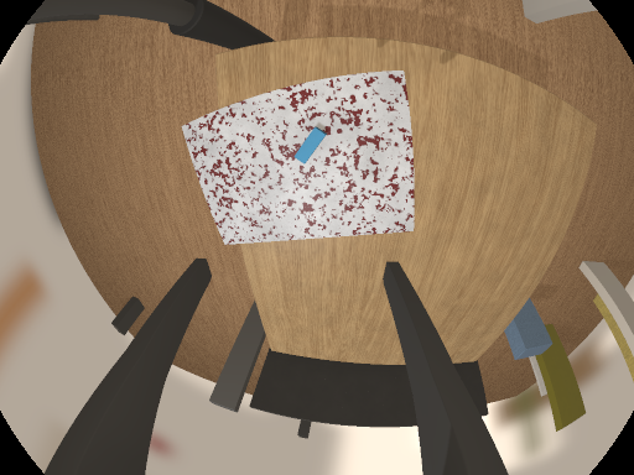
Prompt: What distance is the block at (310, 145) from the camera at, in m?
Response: 0.345 m.

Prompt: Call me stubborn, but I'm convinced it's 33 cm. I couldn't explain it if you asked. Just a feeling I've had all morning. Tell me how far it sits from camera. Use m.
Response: 0.345 m.

